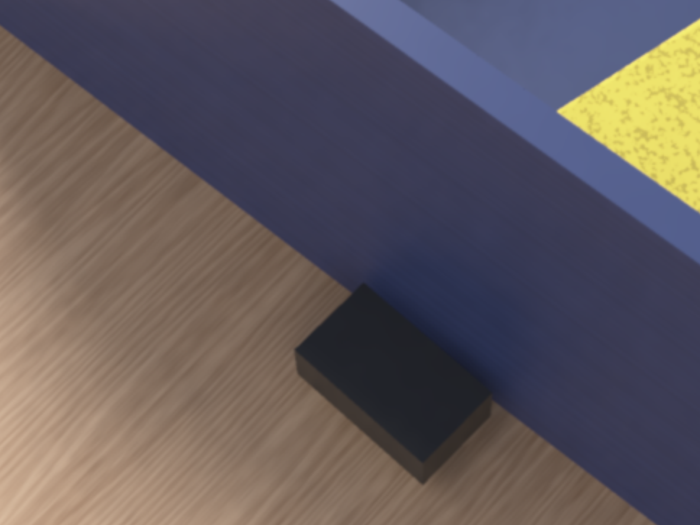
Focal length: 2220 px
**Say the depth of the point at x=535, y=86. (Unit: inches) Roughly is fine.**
around 28 inches

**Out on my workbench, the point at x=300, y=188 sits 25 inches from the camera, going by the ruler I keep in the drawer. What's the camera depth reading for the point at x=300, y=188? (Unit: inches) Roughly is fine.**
25 inches

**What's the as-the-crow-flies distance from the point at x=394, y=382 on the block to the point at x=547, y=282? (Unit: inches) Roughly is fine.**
around 4 inches

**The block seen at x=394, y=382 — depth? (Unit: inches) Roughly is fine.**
around 25 inches

